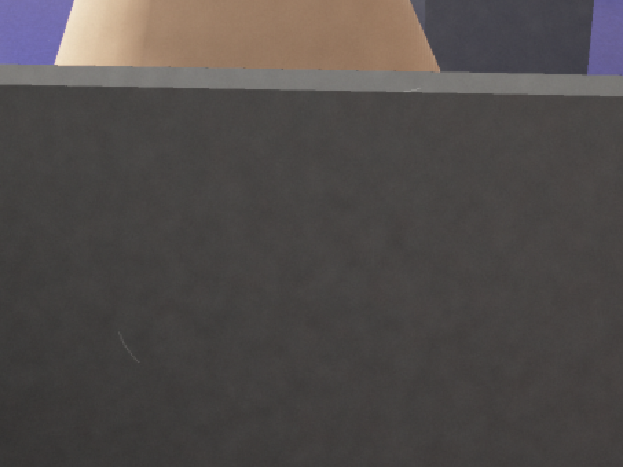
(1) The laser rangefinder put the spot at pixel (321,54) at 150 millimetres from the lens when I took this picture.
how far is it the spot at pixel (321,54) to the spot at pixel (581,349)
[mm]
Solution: 68 millimetres
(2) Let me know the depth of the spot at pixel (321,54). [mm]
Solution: It's 150 millimetres away.
